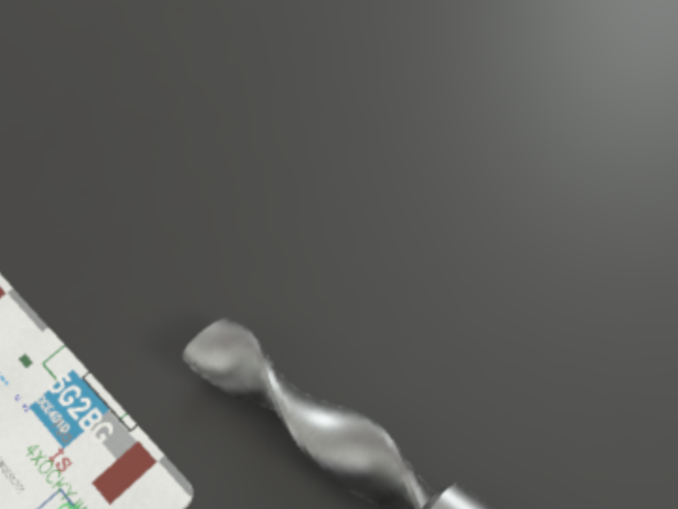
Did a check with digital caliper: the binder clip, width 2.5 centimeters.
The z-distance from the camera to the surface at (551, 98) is 21 centimeters.
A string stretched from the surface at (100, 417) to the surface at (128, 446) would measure 0.9 centimeters.
